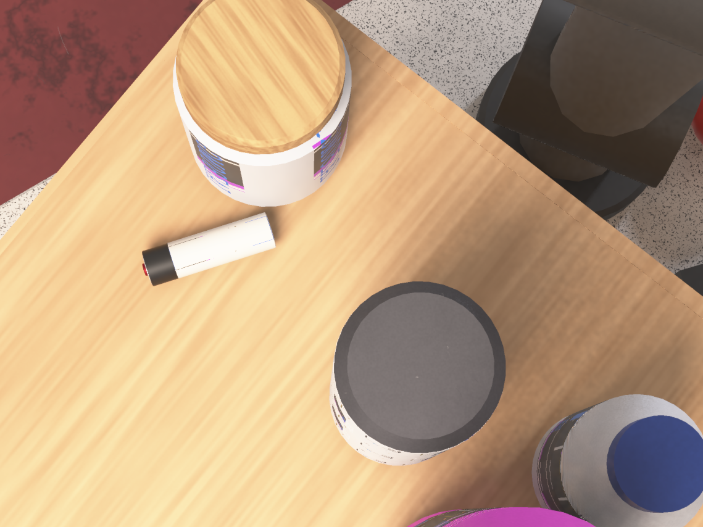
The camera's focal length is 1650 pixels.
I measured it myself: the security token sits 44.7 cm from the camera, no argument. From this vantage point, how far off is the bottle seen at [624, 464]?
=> 51.1 cm
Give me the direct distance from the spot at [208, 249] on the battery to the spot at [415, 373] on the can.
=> 15.1 cm
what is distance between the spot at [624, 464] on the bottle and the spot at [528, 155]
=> 58.5 cm
